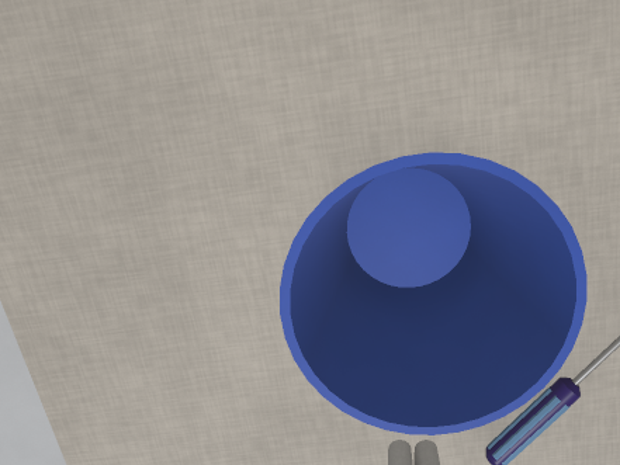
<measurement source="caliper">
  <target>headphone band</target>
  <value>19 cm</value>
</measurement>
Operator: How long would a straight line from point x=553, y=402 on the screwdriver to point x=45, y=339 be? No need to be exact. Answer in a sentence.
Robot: It comes to 25 cm.
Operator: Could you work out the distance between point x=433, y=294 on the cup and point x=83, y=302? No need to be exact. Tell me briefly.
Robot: 17 cm or so.
